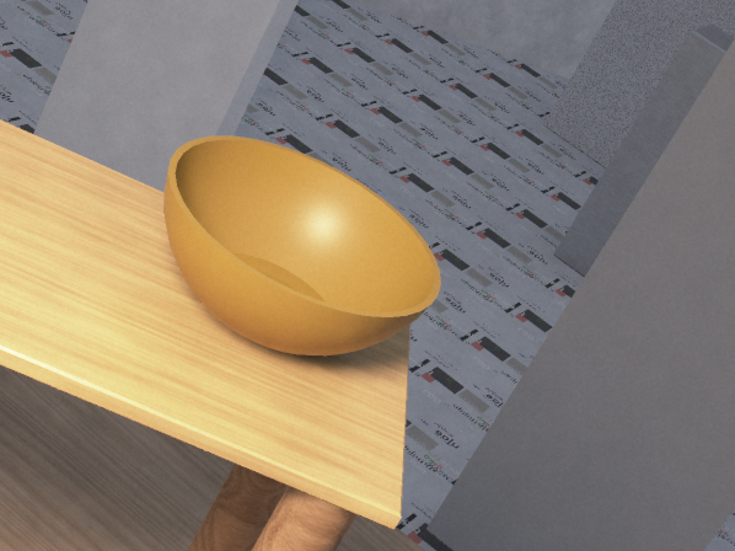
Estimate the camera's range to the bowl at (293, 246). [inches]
28.3 inches
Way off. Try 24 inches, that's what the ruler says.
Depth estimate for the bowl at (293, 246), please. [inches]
24 inches
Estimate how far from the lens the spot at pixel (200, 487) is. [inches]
33.3 inches
